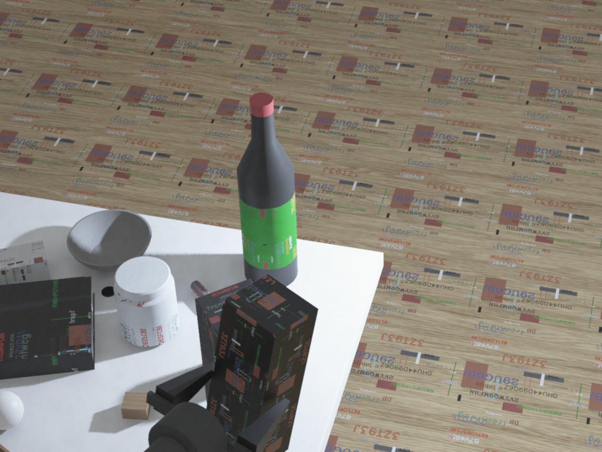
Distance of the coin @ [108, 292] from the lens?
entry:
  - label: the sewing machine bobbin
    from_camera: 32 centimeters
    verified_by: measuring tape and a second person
184 centimeters

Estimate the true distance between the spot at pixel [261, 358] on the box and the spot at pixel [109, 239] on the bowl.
71 centimeters

